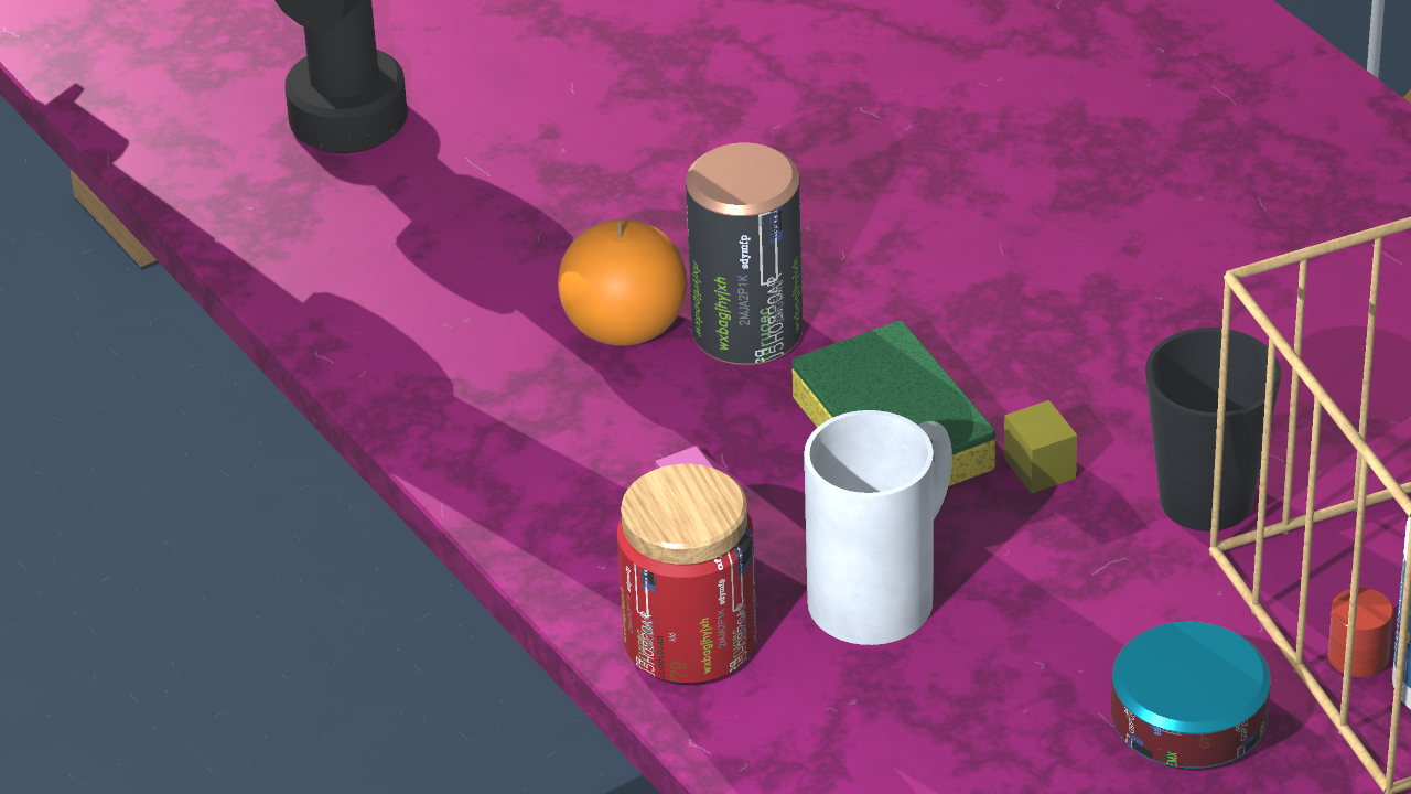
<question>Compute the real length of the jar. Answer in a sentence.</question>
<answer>The true length of the jar, not its pixel size, is 0.12 m.</answer>
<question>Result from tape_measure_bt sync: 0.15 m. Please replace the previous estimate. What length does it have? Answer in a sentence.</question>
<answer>Along its longest axis, the jar measures 0.15 m.</answer>
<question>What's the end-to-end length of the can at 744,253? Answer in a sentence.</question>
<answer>The span of the can at 744,253 along its longest direction is 0.17 m.</answer>
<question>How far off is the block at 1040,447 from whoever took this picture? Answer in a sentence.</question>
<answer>The distance from the camera to the block at 1040,447 is 3.33 m.</answer>
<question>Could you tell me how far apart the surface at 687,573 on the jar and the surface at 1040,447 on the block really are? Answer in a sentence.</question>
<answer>As the crow flies, the surface at 687,573 on the jar to the surface at 1040,447 on the block is 0.32 m.</answer>
